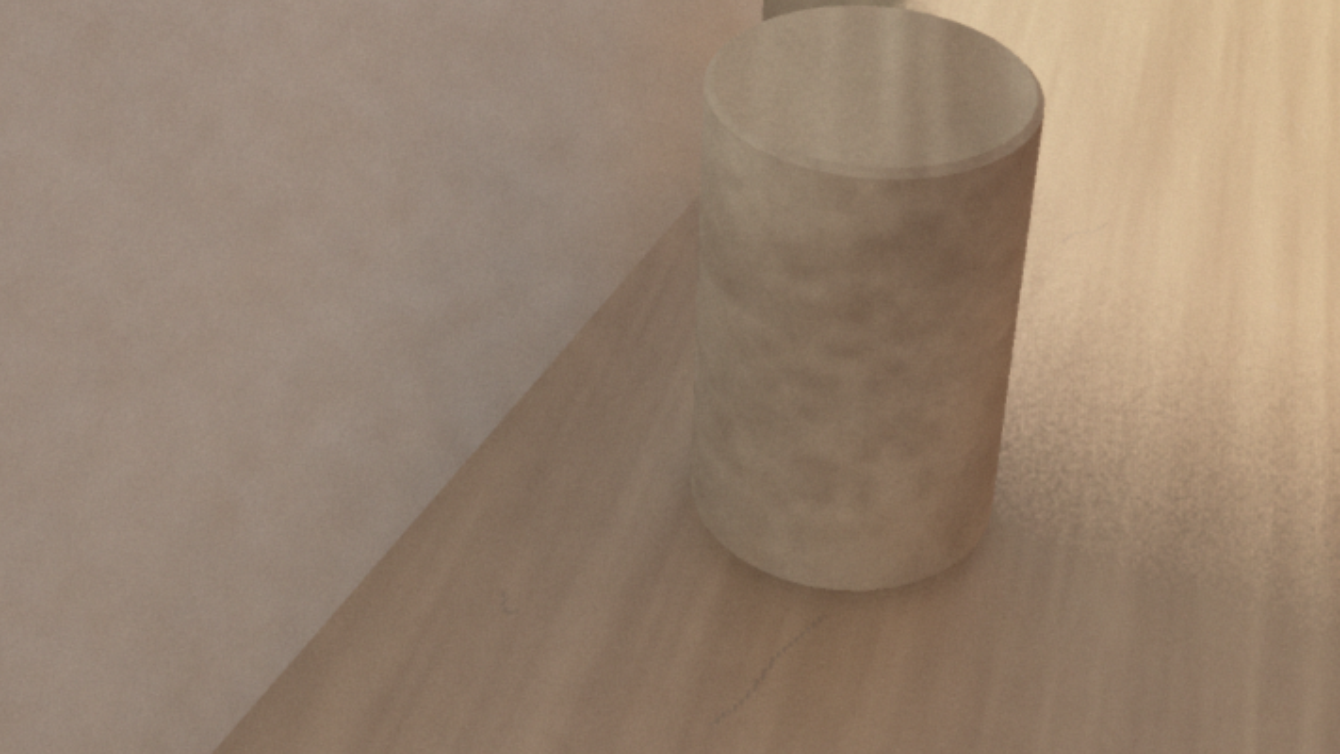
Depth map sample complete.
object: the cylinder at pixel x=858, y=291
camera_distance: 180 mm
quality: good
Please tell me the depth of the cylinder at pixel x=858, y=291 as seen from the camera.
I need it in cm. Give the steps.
Distance ≈ 18.0 cm, as given
There's nothing to calculate: the depth is 18.0 cm.
